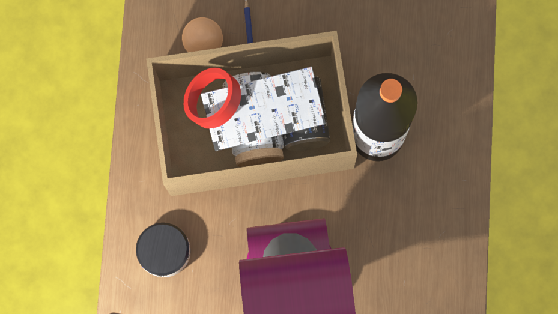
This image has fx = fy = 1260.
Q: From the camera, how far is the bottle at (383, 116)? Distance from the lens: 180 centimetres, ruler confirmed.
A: 180 centimetres.
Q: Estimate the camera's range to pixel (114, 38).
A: Roughly 303 centimetres.
